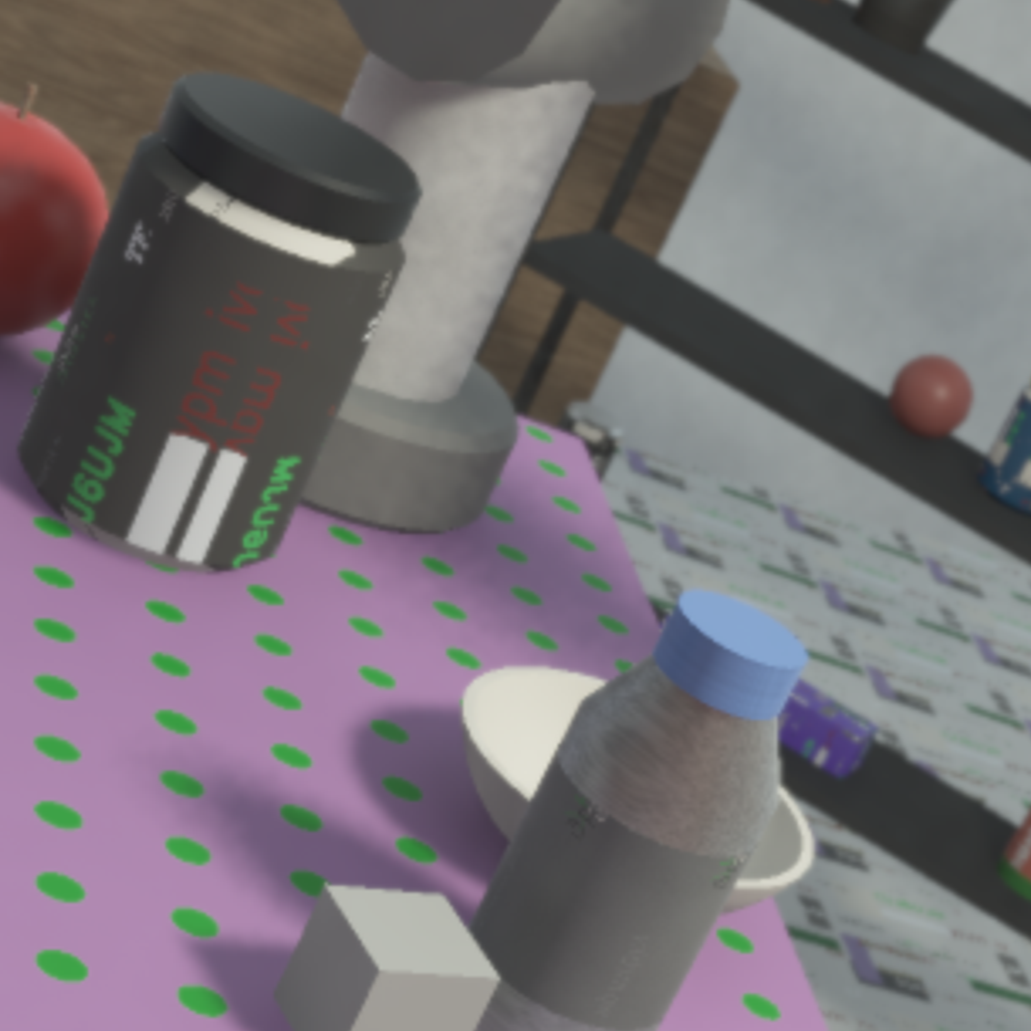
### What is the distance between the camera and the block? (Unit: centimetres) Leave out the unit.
54.4

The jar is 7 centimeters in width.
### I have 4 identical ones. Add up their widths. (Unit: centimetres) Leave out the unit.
28

